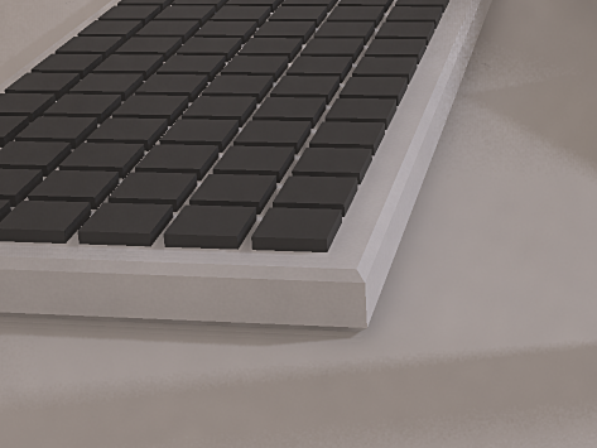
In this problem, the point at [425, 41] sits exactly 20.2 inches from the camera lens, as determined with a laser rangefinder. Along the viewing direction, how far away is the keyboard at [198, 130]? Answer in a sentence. The camera is separated from the keyboard at [198, 130] by 17.2 inches.
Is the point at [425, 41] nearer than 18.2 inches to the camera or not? No.
